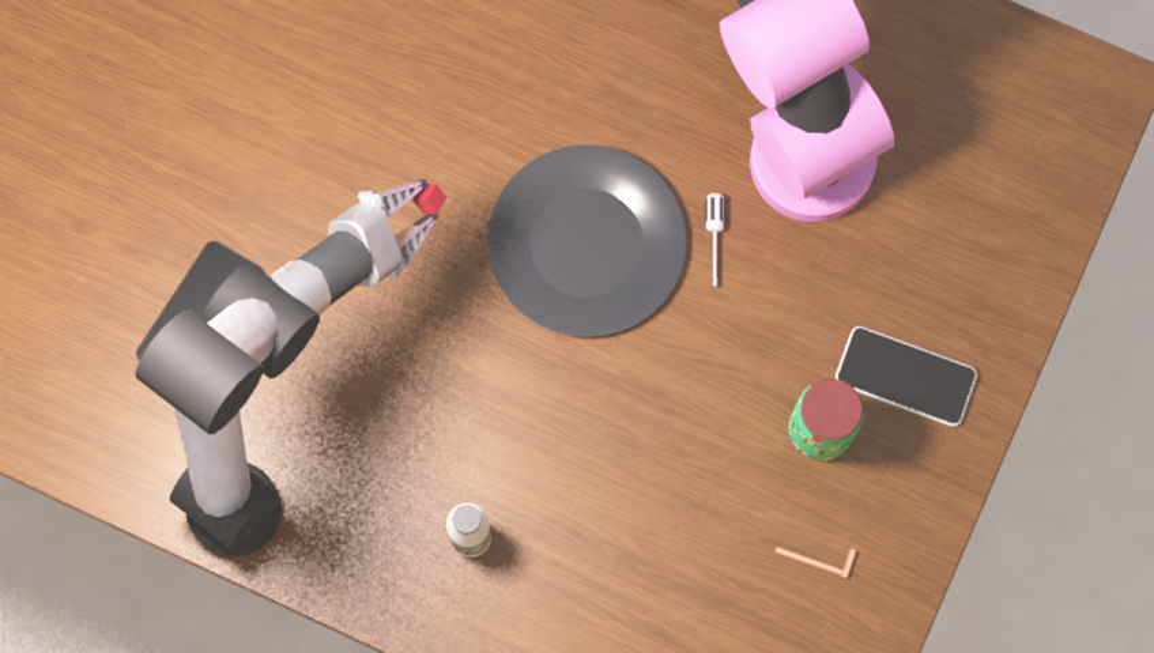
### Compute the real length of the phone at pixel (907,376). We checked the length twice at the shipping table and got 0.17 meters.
0.17 meters.

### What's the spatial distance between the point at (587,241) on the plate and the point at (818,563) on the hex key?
0.52 meters

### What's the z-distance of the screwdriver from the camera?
That's 3.26 meters.

